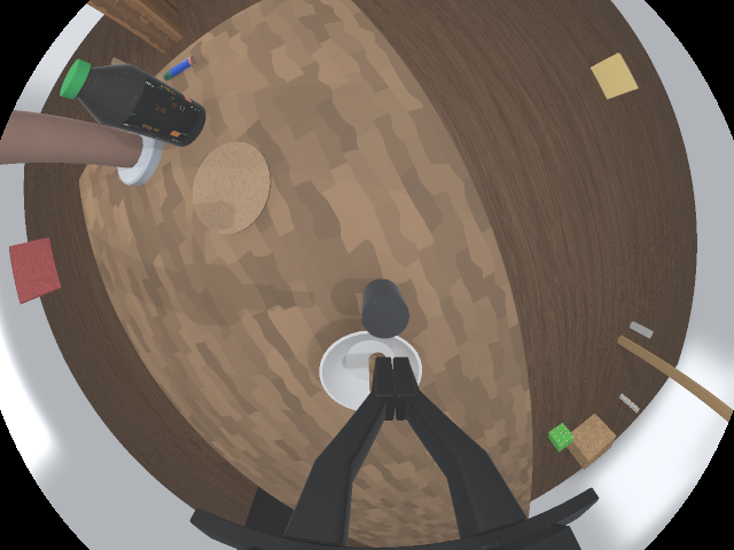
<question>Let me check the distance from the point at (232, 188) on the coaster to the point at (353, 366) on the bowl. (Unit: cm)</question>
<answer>approximately 23.2 centimetres</answer>
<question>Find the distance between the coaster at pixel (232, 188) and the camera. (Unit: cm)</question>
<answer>approximately 21.3 centimetres</answer>
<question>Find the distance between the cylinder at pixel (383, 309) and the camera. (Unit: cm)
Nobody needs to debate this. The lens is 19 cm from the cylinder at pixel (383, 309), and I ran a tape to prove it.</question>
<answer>19 centimetres</answer>
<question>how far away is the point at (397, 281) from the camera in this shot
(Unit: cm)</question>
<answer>approximately 23.9 centimetres</answer>
